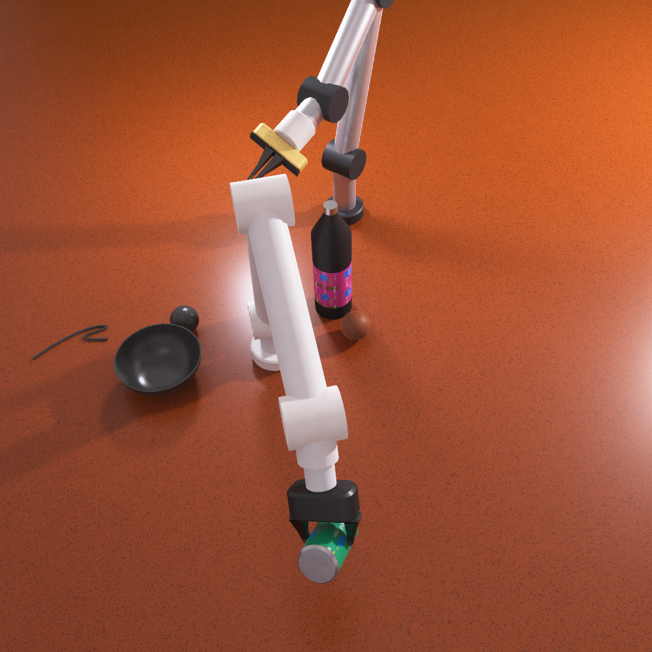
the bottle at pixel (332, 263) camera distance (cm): 153.7
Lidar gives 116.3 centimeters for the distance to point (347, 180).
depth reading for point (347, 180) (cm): 116.3
